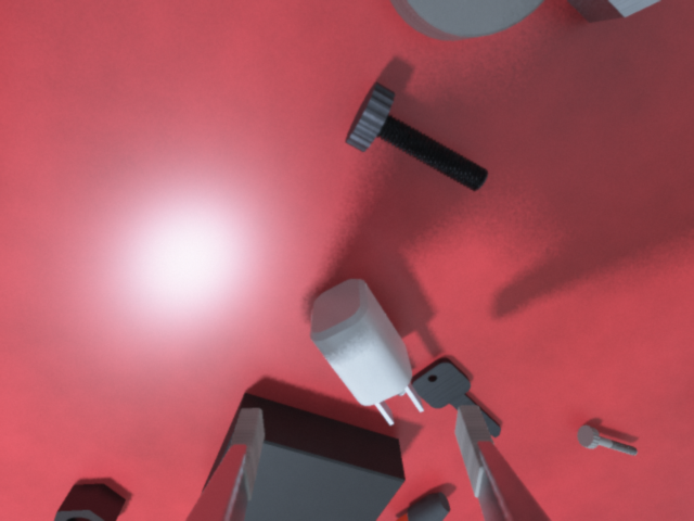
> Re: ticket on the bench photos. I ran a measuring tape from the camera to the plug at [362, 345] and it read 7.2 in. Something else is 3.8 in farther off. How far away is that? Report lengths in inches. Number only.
11
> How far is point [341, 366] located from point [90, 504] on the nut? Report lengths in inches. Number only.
8.1
